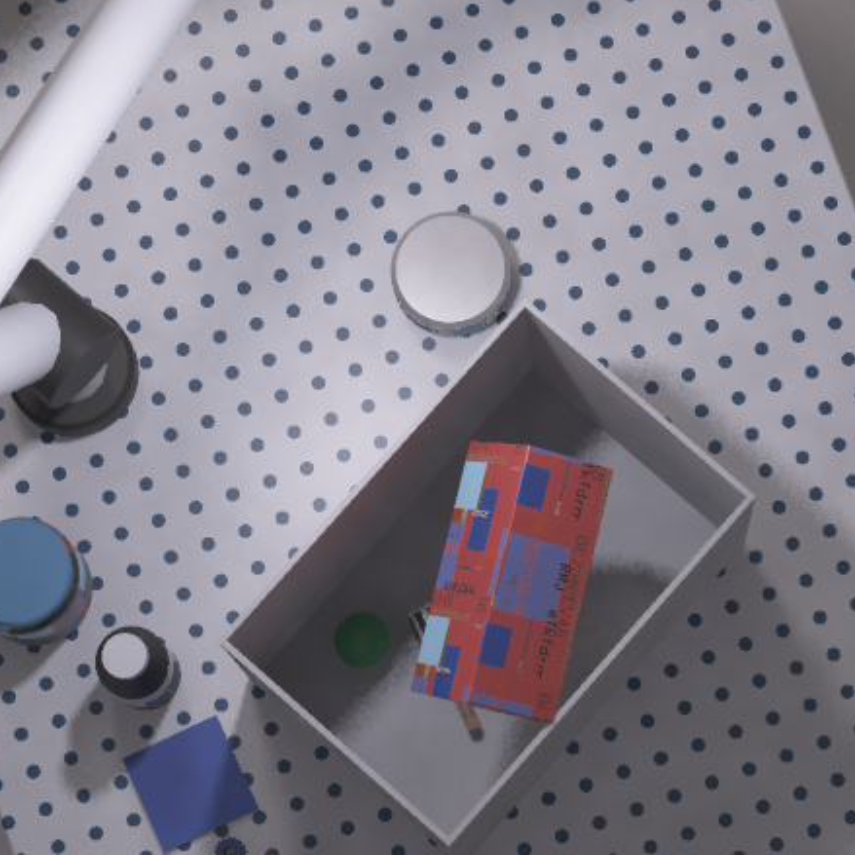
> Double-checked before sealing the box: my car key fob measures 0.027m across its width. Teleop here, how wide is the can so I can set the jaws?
0.08m
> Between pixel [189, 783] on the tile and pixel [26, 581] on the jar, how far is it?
0.19m
